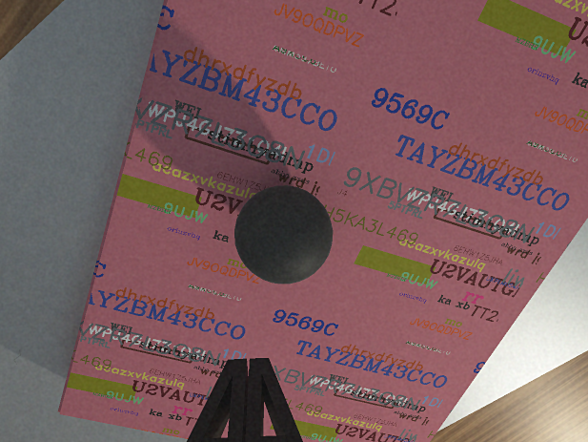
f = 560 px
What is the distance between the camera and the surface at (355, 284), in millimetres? 197 millimetres.
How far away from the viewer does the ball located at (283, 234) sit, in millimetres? 153 millimetres.
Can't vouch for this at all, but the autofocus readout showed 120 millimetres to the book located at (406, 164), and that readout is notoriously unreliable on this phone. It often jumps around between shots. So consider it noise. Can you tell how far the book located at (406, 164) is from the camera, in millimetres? 176 millimetres.
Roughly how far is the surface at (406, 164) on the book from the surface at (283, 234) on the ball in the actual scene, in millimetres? 50 millimetres.
